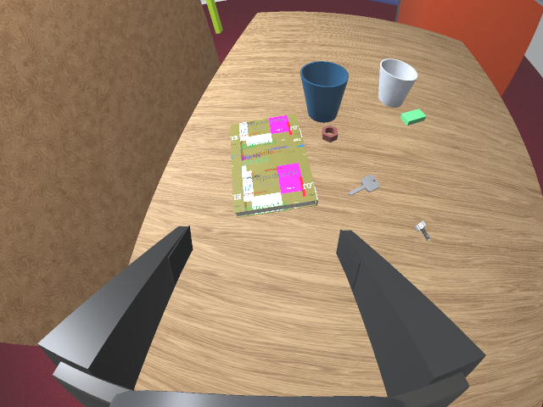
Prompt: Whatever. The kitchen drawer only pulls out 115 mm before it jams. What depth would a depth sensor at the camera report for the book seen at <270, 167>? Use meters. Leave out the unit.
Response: 0.357

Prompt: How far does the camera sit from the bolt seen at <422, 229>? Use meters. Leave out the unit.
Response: 0.292

